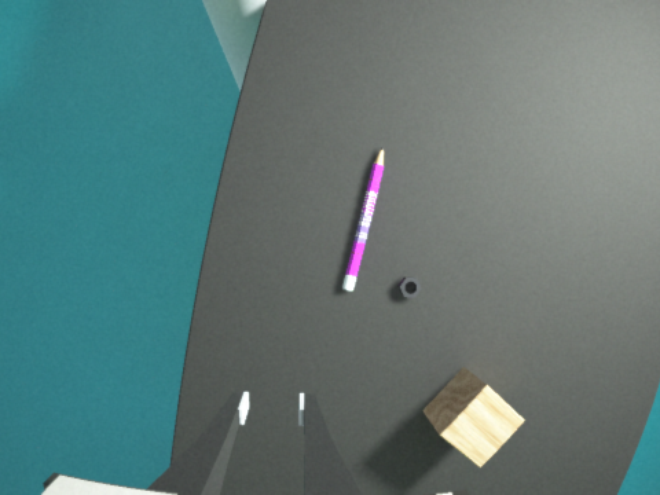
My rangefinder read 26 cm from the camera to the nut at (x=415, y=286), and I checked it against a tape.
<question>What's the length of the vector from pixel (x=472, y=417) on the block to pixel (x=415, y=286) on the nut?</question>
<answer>8.7 cm</answer>
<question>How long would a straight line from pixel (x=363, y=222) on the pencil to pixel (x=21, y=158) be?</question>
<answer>85.6 cm</answer>
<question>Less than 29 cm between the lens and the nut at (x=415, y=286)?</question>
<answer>yes</answer>
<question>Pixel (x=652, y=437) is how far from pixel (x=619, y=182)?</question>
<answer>105.4 cm</answer>
